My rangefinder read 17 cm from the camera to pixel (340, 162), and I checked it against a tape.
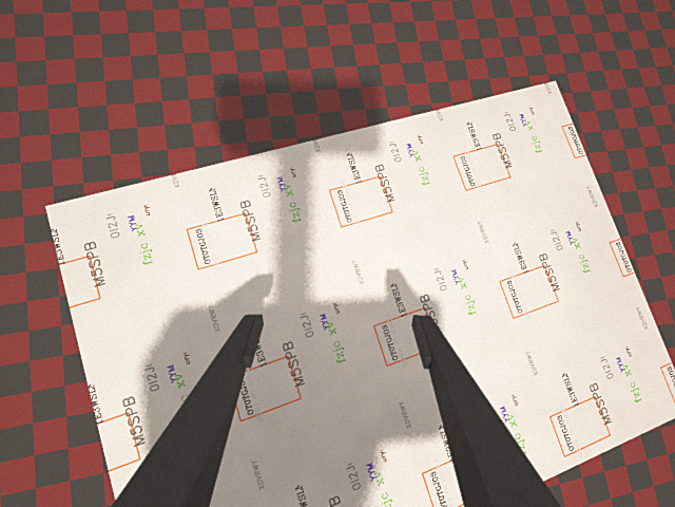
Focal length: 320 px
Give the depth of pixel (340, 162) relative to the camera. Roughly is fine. 17 cm.
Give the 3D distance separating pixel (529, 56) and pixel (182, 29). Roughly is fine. 20 cm.
